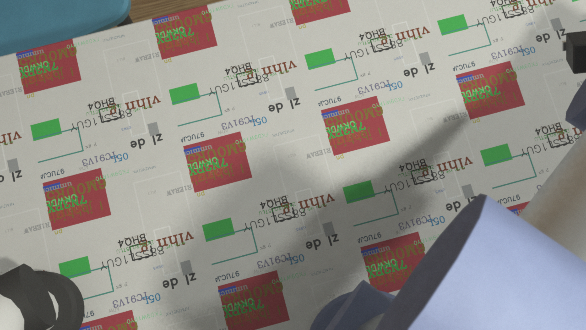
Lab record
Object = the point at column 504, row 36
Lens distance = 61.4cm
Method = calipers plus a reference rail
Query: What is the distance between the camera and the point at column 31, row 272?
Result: 49.5cm
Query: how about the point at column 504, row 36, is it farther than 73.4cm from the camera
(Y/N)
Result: N
